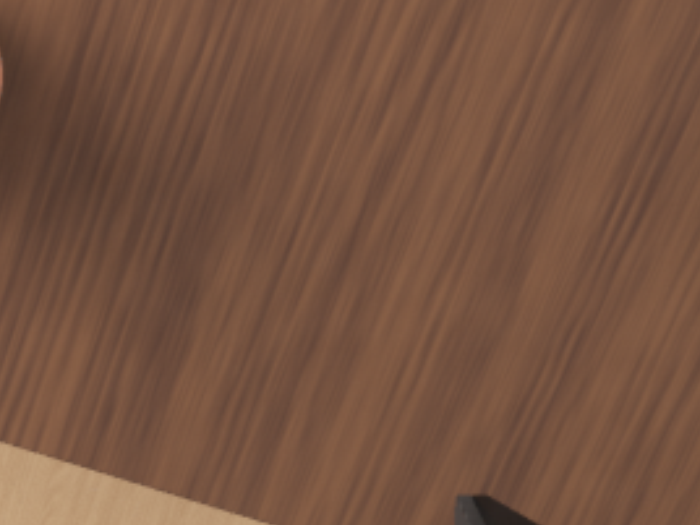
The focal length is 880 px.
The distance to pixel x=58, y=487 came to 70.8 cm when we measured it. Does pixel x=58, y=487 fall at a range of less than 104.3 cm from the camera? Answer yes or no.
yes
